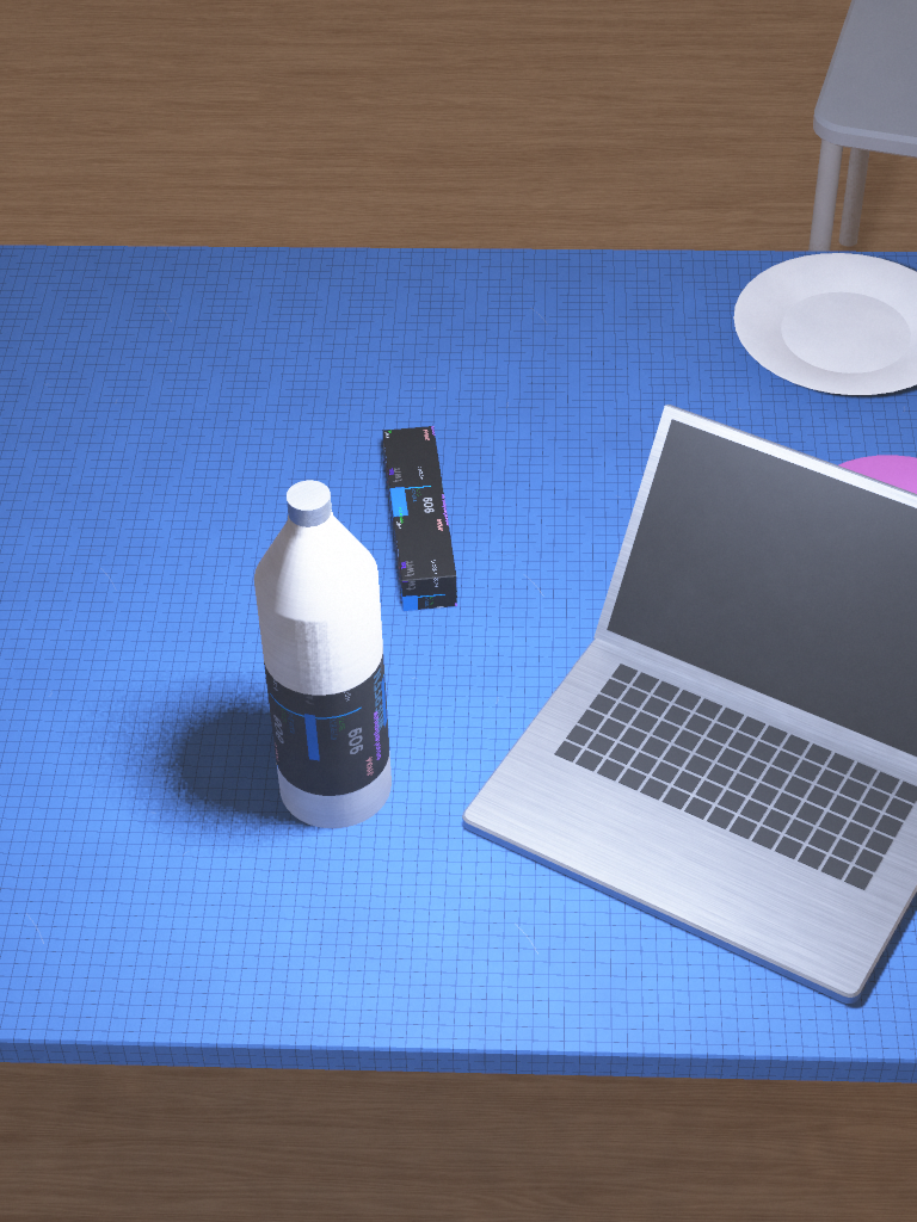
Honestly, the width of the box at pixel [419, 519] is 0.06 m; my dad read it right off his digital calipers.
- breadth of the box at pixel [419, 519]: 0.06 m
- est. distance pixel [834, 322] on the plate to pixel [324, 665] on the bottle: 0.97 m
